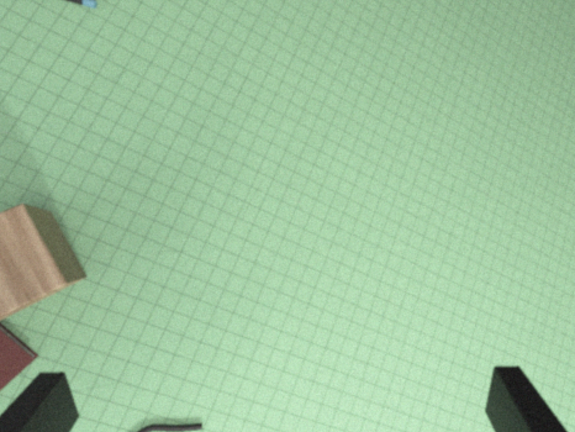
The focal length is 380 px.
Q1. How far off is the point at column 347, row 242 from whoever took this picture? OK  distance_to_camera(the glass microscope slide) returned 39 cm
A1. 38.2 cm

